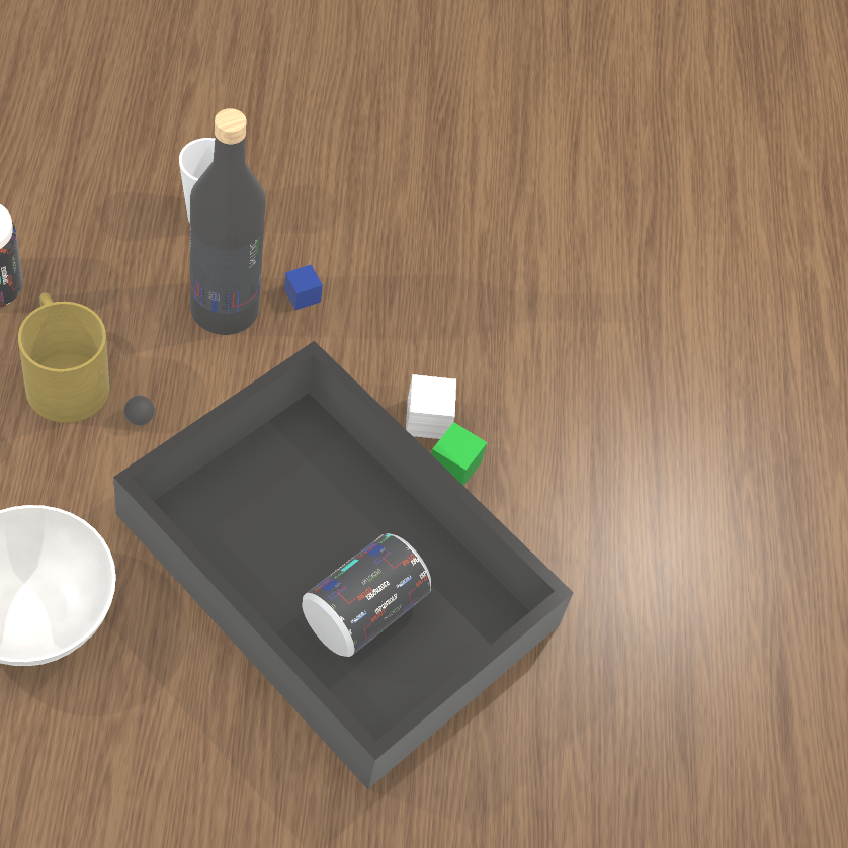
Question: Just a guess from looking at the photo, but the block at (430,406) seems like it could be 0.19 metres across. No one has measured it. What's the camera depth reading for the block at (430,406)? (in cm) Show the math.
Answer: Real span ≈ 5.0 cm
Endpoints: (407, 404), (454, 409)
Span in pixels = √((454 − 407)² + (409 − 404)²) = 47 px
Focal length ≈ 1650 px
Depth = focal length × real span ÷ span in pixels = 1650 × 5.0 ÷ 47 = 175.5 cm
